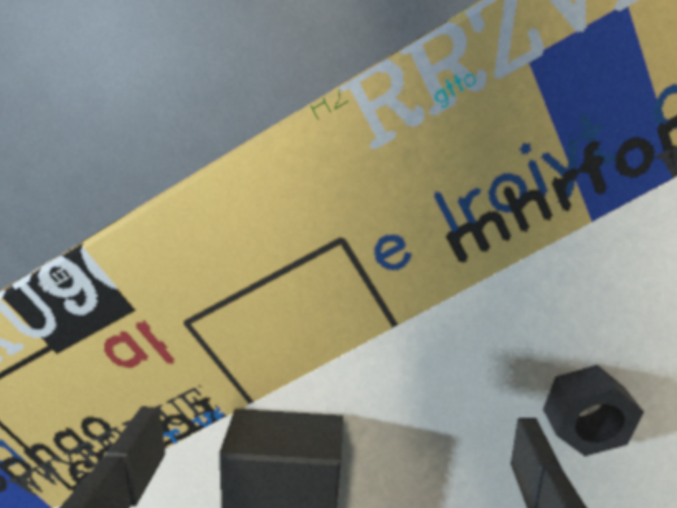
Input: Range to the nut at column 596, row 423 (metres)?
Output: 0.207 meters
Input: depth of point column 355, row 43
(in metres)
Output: 0.777 meters
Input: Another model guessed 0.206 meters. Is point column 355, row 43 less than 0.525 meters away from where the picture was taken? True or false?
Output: false
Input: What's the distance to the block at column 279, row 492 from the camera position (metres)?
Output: 0.198 meters
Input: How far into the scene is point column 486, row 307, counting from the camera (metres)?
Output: 0.195 meters
